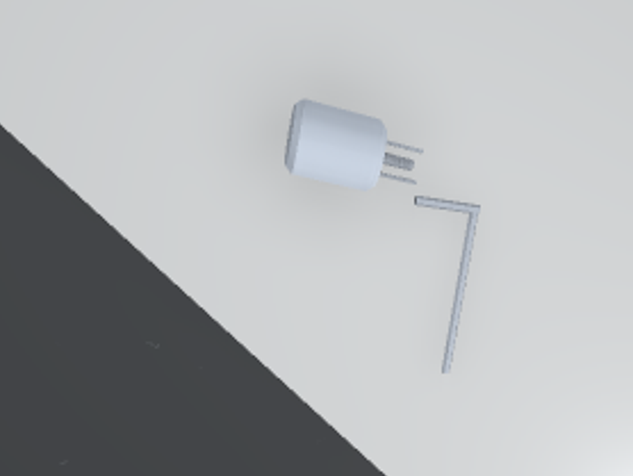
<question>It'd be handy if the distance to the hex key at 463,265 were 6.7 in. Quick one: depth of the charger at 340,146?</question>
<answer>10.1 in</answer>
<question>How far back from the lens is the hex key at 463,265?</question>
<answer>11.9 in</answer>
